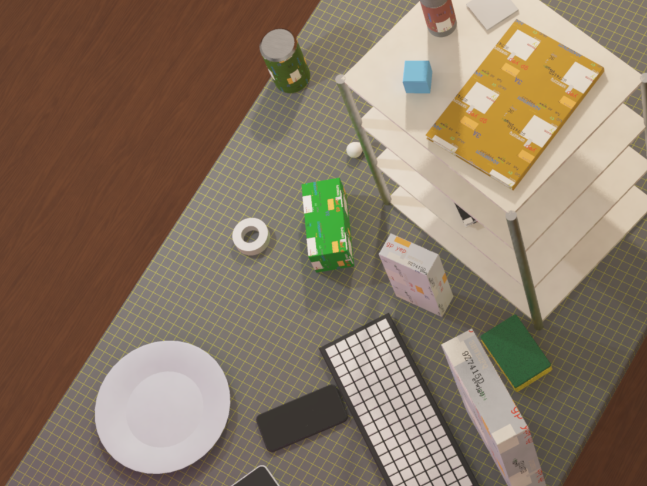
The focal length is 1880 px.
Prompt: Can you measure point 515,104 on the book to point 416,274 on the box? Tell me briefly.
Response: About 1.2 ft, straight-line.

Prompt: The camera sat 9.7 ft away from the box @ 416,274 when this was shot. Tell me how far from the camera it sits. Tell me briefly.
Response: I'll go with the given 9.7 ft.

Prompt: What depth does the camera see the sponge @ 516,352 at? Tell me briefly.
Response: 9.9 ft from the camera.

